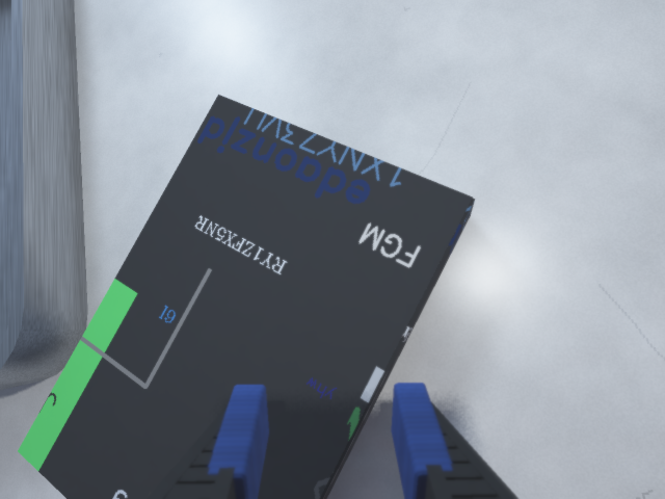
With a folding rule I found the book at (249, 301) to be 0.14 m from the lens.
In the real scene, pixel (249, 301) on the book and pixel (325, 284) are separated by 0.028 m, point to point.
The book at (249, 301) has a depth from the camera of 0.14 m.
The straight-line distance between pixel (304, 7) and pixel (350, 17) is 0.023 m.
